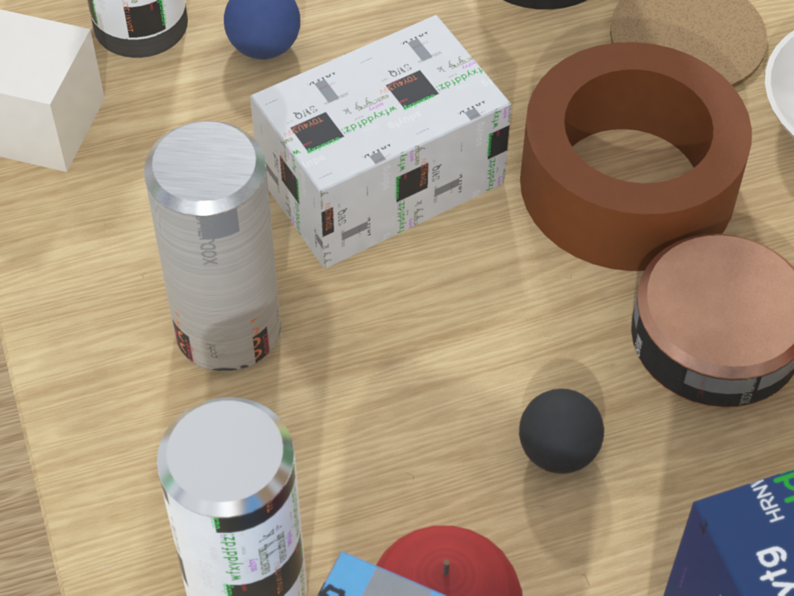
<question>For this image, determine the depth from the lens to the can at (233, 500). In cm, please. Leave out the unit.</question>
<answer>63.2</answer>
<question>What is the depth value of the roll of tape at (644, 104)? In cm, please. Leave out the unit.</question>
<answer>89.5</answer>
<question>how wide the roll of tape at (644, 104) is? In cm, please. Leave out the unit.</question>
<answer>11.1</answer>
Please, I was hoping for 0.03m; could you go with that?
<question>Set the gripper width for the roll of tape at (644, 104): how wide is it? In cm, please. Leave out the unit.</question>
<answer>11.1</answer>
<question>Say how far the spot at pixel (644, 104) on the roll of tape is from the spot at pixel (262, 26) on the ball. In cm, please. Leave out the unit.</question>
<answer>21.1</answer>
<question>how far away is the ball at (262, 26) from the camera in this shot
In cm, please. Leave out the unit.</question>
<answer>90.9</answer>
